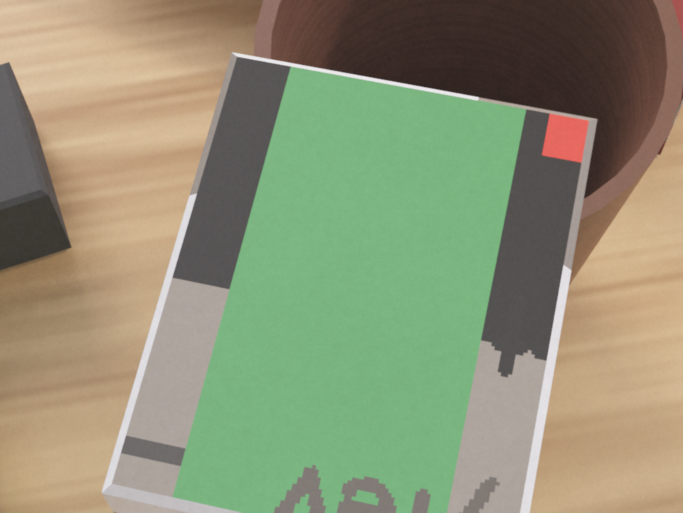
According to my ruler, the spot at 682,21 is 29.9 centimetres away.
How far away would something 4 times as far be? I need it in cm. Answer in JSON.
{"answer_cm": 119.6}
